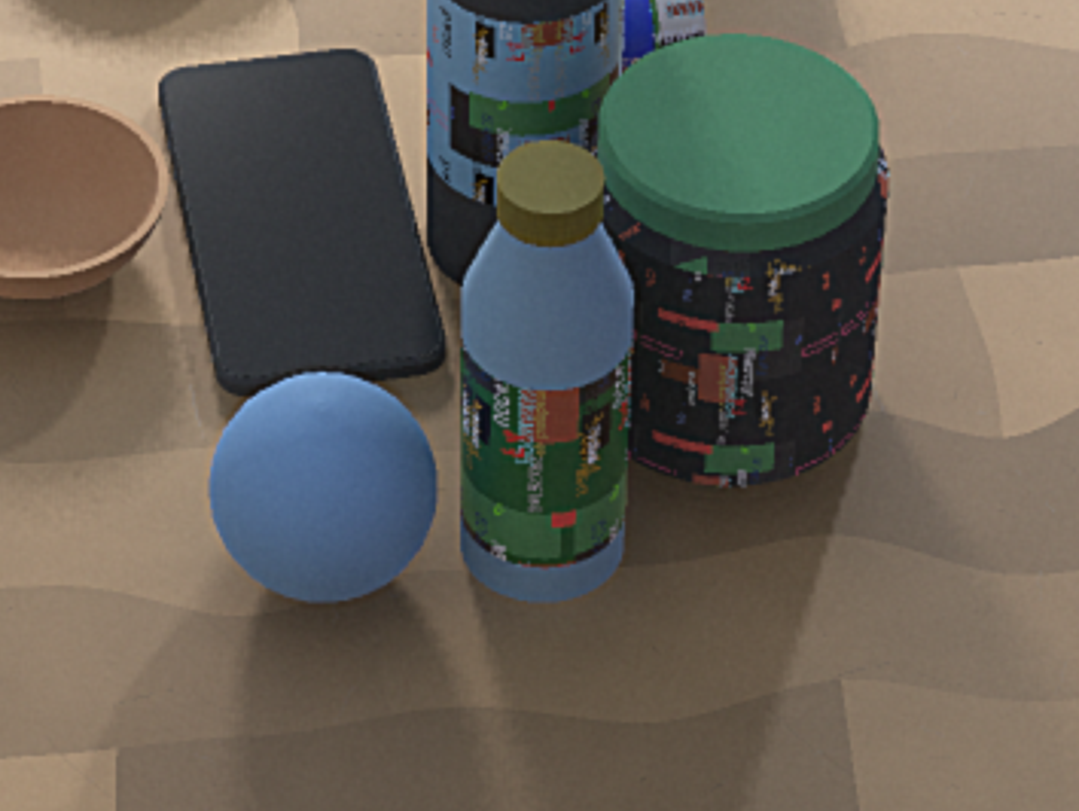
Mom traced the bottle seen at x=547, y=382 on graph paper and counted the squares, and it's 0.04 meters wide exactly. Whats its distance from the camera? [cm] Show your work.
Physical size = 4.0 cm, as given
Edge pixels: (461, 371), (629, 371)
Size in pixels = 629 − 461 = 168 px
Focal length ≈ 5070 px
Depth = focal length × physical size ÷ size in pixels = 5070 × 4.0 ÷ 168 = 120.7 cm
